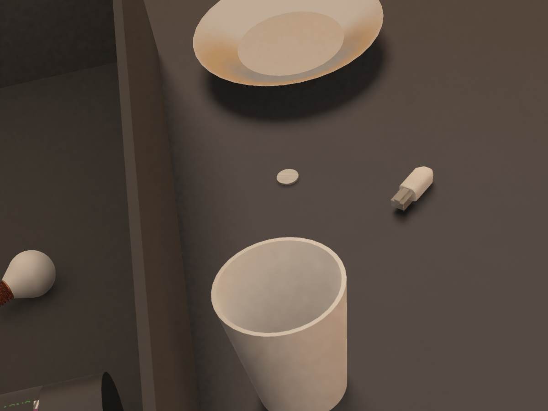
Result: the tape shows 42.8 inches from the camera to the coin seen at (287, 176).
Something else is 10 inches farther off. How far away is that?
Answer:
It works out to 52.8 inches.
